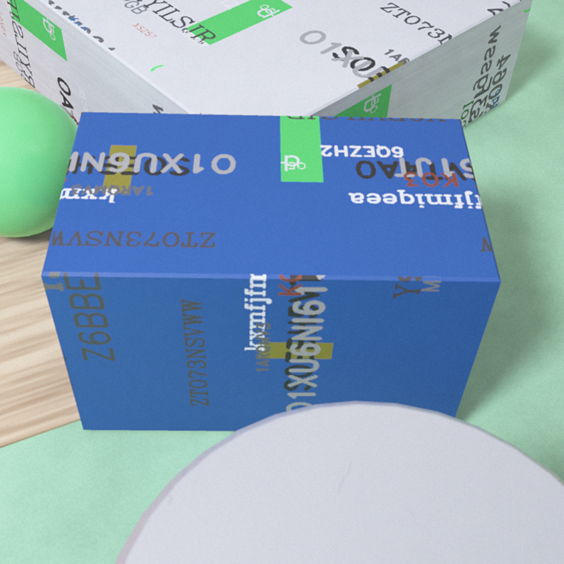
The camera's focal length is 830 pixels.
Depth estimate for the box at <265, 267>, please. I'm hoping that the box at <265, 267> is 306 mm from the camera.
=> Around 219 mm.
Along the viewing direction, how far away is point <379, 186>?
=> The depth is 242 mm.
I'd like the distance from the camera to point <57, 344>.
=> Close to 296 mm.
